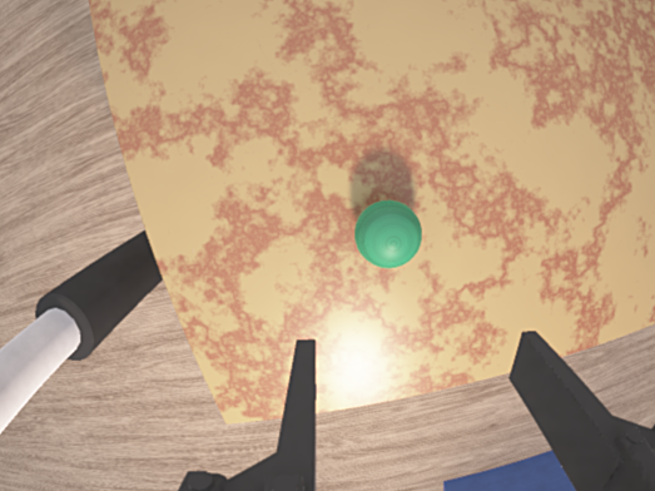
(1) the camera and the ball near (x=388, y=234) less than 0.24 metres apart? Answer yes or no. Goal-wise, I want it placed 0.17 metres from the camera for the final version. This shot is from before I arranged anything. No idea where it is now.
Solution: no
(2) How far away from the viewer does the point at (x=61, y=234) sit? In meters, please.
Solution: 1.06
